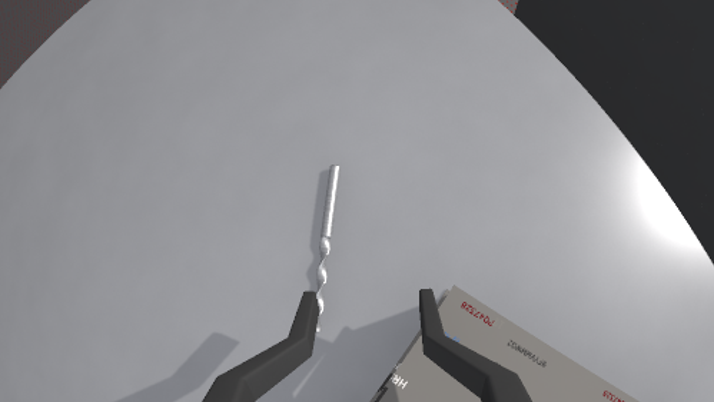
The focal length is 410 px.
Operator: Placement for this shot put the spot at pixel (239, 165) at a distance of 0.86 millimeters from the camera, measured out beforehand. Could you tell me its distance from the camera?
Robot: 0.86 millimeters can't be right. It looks like about 195 millimeters.
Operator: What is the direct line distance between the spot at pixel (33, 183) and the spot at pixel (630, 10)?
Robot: ~702 millimeters
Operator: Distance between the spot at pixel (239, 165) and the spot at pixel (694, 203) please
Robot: My estimate is 715 millimeters.
